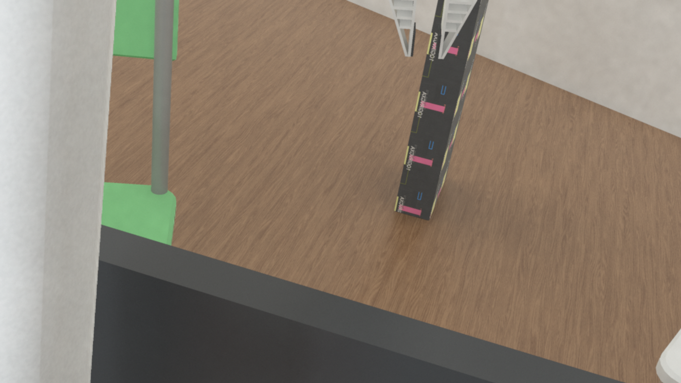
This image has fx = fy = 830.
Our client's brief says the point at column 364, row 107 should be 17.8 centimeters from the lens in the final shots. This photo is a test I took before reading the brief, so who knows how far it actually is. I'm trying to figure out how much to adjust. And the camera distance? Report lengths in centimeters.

About 284.4 centimeters.

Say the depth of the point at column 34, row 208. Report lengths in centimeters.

12.1 centimeters from the camera.

